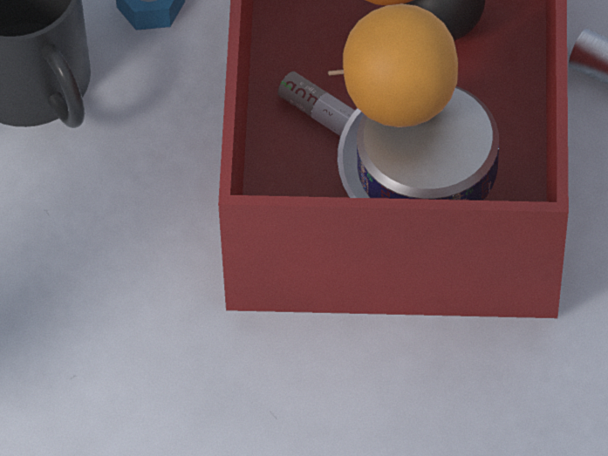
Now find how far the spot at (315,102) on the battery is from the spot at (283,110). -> 3 centimetres
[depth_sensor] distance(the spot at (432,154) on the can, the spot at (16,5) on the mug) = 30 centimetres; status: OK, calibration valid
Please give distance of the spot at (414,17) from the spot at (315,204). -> 13 centimetres
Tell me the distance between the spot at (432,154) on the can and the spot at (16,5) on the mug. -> 30 centimetres
